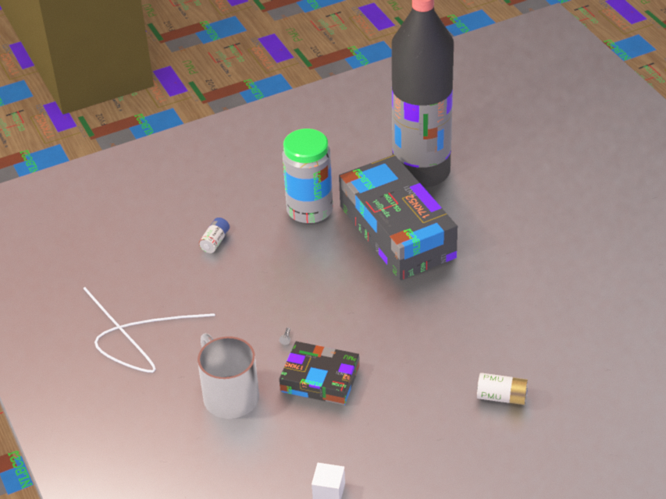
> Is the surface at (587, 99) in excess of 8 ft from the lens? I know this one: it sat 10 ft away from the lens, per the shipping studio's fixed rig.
Yes.
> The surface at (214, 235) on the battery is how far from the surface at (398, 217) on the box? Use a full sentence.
A straight line from the surface at (398, 217) on the box to the surface at (214, 235) on the battery would be 1 ft long.
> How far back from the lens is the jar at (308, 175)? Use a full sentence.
Along the camera's viewing axis, the jar at (308, 175) is 9 ft out.
